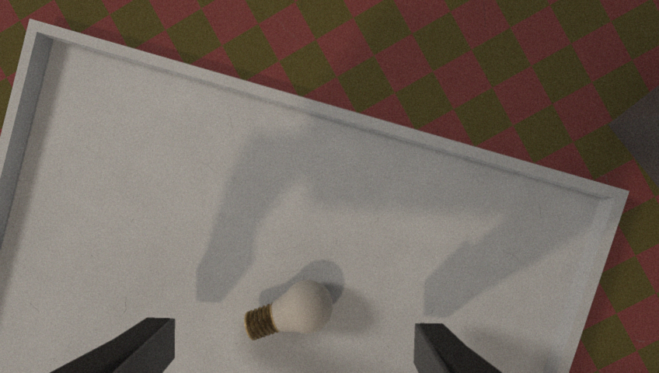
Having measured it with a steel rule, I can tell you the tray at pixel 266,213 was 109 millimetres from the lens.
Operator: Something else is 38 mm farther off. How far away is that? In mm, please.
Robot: 147 mm.
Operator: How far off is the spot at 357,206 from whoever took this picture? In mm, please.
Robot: 108 mm.
